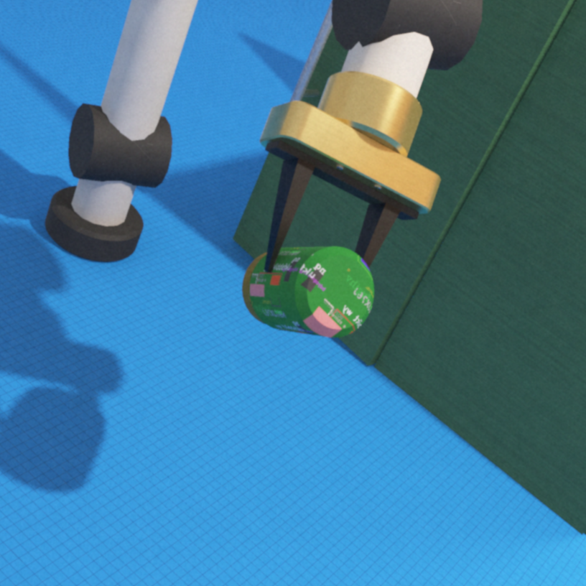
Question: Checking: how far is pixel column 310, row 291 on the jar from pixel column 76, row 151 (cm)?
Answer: 46

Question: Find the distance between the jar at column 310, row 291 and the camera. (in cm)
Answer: 65

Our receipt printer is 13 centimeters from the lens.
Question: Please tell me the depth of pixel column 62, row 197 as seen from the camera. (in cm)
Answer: 106

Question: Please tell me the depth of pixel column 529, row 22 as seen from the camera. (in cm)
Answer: 89

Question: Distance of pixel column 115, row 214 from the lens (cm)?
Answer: 105

